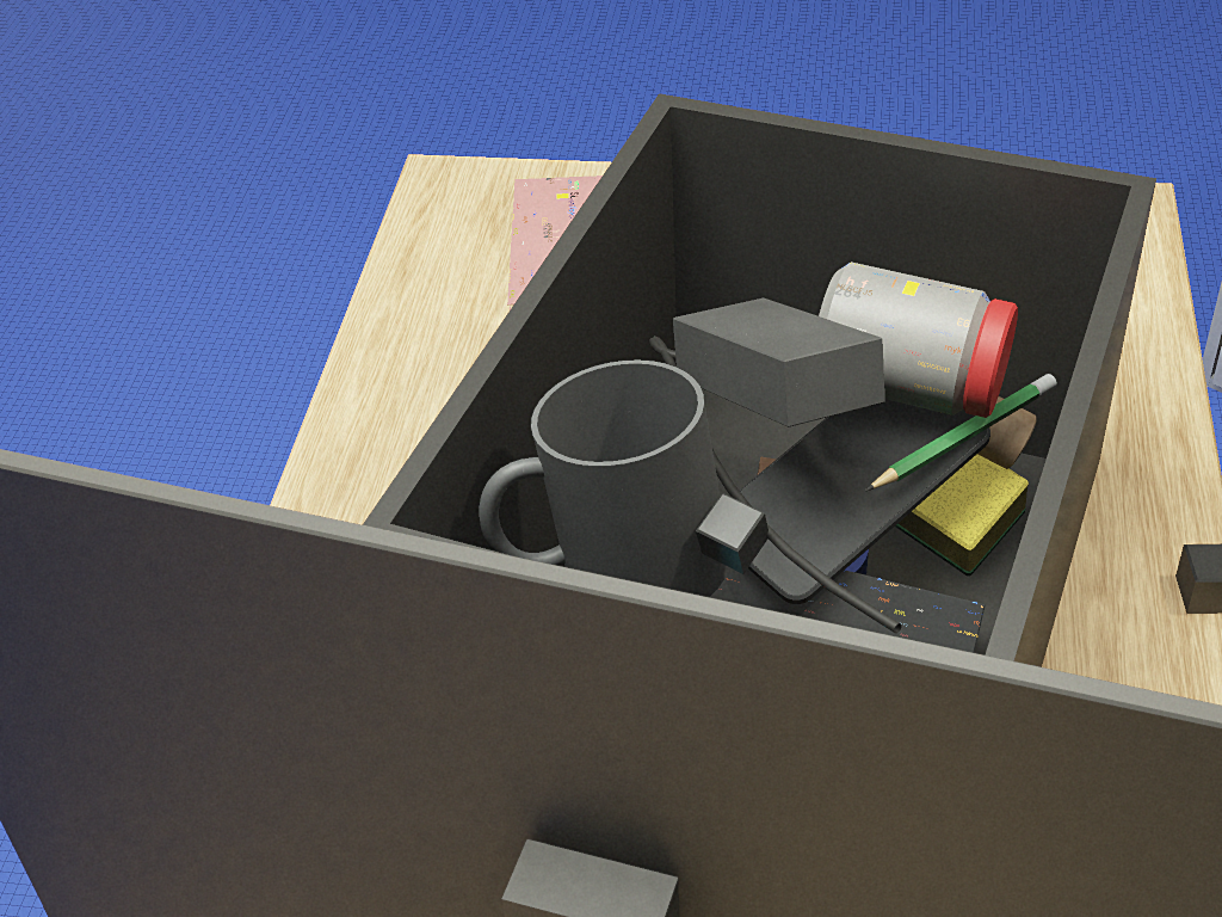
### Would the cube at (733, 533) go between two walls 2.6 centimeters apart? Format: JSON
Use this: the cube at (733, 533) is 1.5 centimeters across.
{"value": true}

